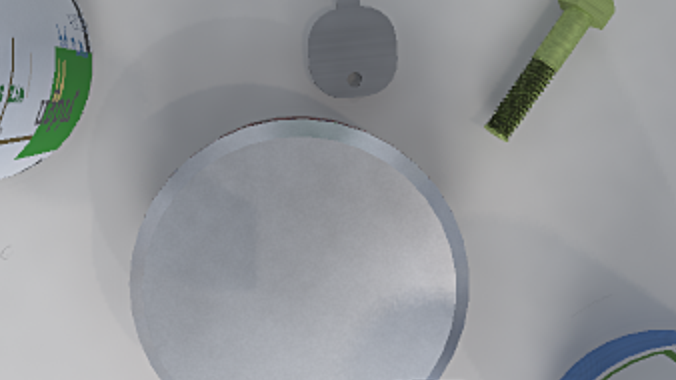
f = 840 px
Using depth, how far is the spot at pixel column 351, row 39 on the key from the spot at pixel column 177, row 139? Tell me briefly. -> 55 mm
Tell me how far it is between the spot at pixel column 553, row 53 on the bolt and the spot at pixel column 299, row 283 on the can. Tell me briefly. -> Approximately 89 mm.
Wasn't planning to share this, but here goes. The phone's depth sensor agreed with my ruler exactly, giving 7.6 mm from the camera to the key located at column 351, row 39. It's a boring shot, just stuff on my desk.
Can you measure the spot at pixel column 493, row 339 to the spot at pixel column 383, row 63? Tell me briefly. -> Just about 85 mm.
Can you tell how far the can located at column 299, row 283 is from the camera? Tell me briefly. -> I'd say 206 mm.
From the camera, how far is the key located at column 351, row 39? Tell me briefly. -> That 7.6 mm doesn't fit this picture. I'd estimate 231 mm.
